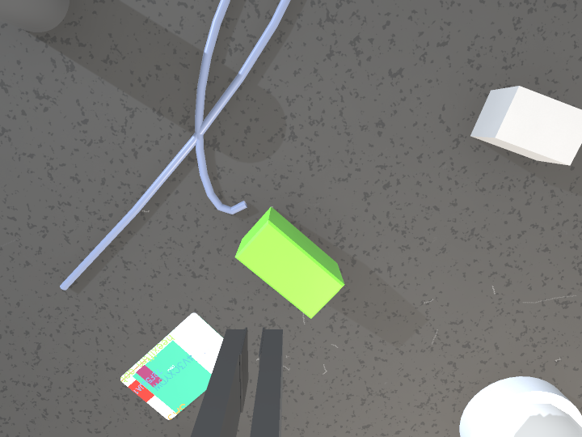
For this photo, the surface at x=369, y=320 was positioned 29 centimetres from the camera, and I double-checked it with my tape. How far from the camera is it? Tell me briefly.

Based on your figure, 29 centimetres.

